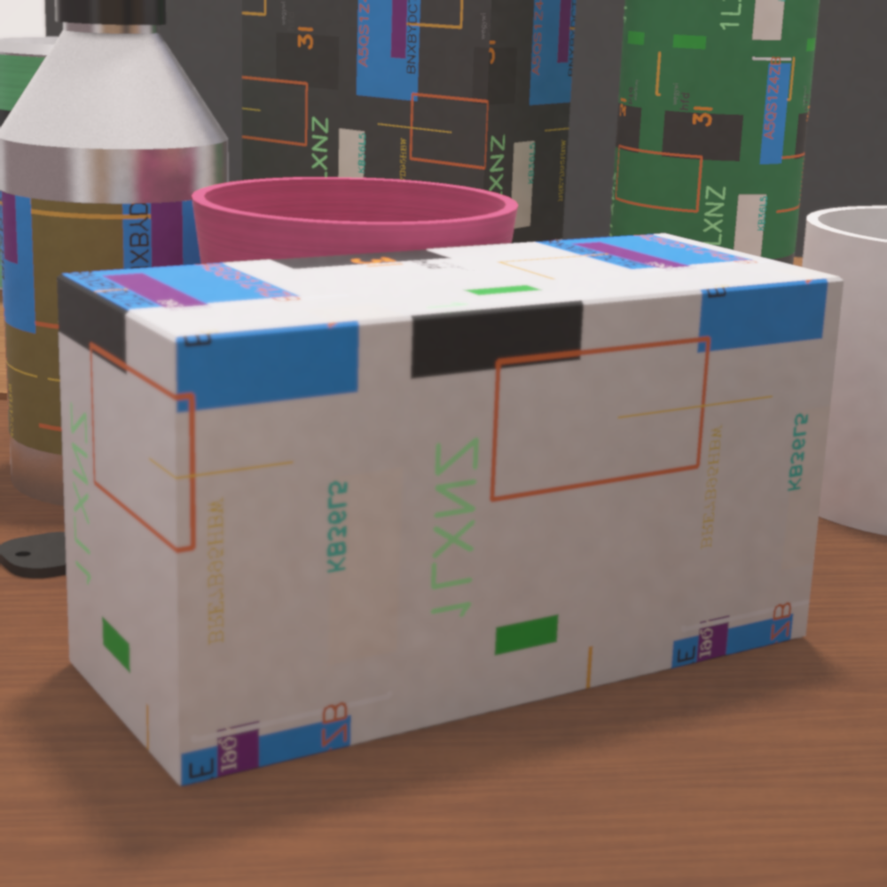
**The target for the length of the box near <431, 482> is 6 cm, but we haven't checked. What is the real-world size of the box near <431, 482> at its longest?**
16.9 cm

